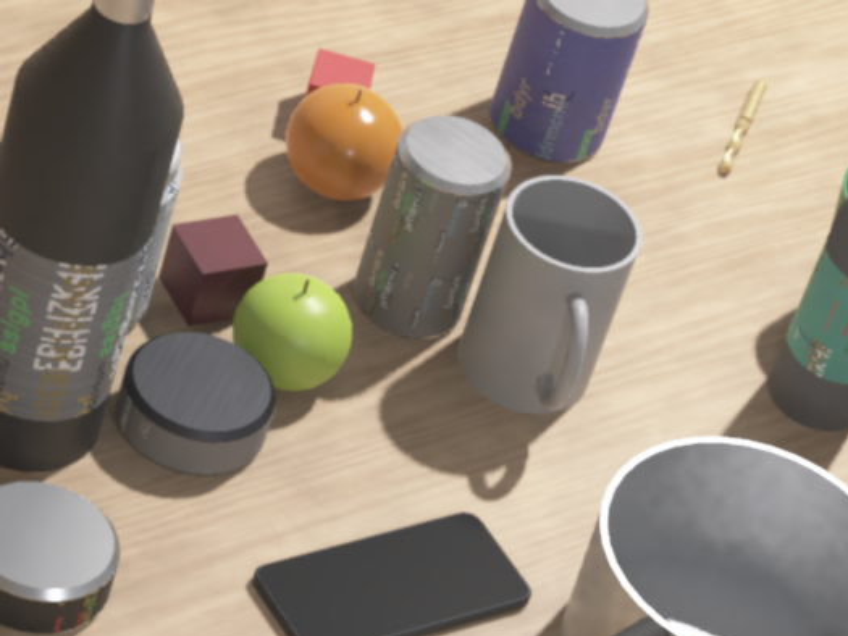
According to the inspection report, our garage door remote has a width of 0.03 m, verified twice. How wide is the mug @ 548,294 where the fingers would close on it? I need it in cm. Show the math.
Depth: about 238.7 cm
Endpoints: (484, 272), (612, 317)
Size in the image = sqrt((612 - 484)^2 + (317 - 272)^2) = 136 px
Focal length: about 4200 px
True size = depth * size in the image / focal length = 238.7 * 136 / 4200 = 7.7 cm
